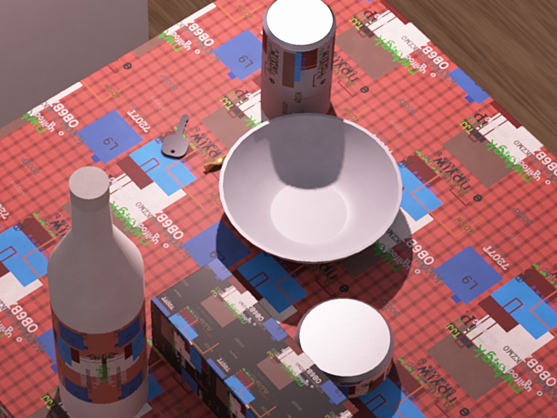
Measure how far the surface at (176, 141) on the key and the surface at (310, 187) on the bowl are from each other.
0.4 feet
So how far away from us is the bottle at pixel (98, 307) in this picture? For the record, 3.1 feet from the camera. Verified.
3.1 feet
